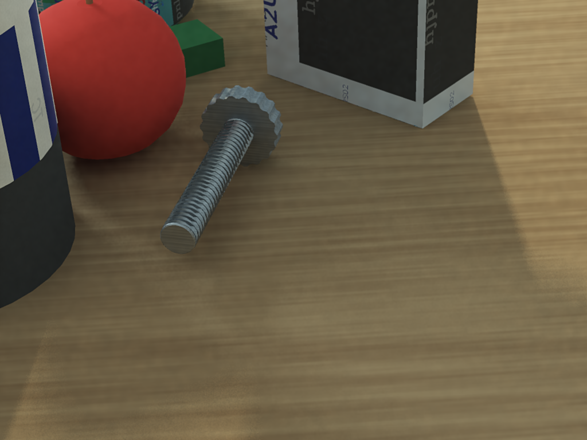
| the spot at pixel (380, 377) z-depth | 0.315 m |
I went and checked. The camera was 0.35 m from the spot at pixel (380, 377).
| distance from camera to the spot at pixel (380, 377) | 0.35 m |
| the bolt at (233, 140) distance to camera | 0.434 m |
